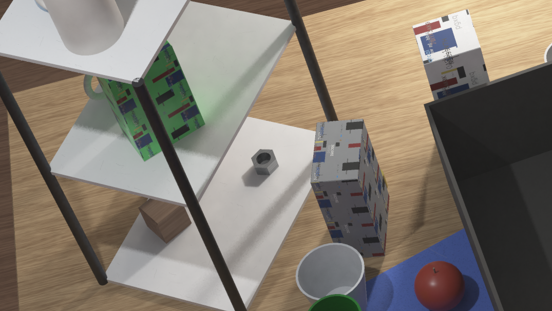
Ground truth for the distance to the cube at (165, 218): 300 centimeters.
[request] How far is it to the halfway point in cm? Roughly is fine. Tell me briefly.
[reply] That comes to 150 centimeters.
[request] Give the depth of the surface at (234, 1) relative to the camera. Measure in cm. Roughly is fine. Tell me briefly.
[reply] 443 centimeters from the camera.
